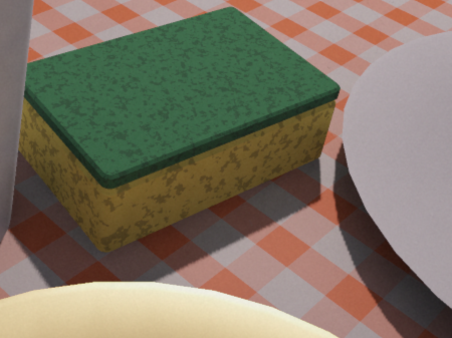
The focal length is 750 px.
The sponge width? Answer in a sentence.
It measures about 7 centimetres.

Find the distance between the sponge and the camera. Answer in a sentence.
That's 25 centimetres.

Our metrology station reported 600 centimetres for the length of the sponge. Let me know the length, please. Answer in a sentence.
It looks closer to 11 centimetres, so I'd double-check that 600 centimetres.

